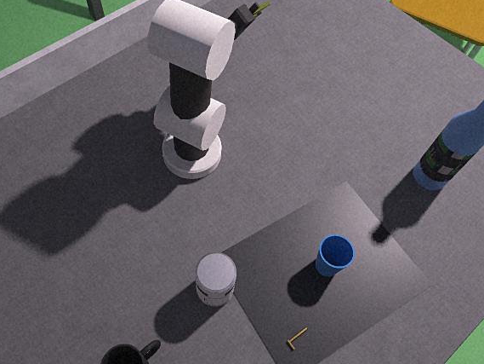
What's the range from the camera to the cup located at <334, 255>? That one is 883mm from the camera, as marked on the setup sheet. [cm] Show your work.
Distance from the camera ≈ 88.3 cm (as stated)
Answer: 88.3 cm
